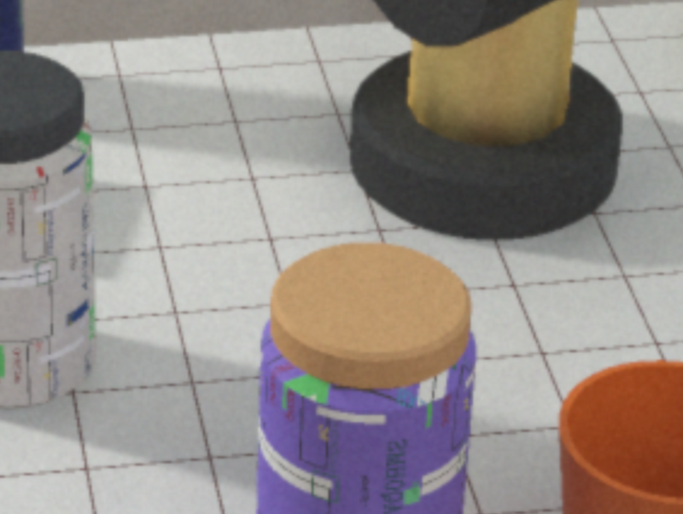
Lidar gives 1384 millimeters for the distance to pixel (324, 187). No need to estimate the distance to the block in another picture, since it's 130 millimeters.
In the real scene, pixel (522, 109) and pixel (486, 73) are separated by 29 millimeters, point to point.
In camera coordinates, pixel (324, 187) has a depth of 1384 millimeters.
